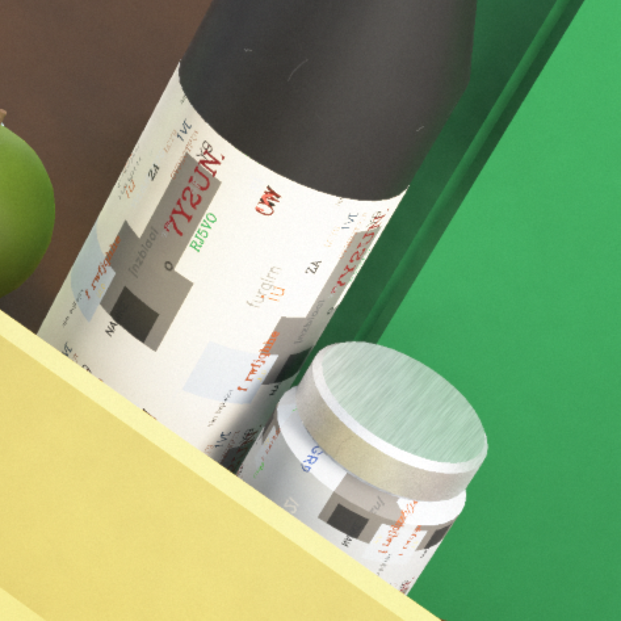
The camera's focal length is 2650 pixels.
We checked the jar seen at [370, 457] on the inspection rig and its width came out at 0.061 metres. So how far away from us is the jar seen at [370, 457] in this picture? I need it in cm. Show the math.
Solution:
Physical span ≈ 6.1 cm (from the question)
Opposite edges: (288, 390), (460, 511)
Span in the image = √((460 − 288)² + (511 − 390)²) = 210 px
Depth = focal length × physical span ÷ span in the image = 2650 × 6.1 ÷ 210 = 77.0 cm
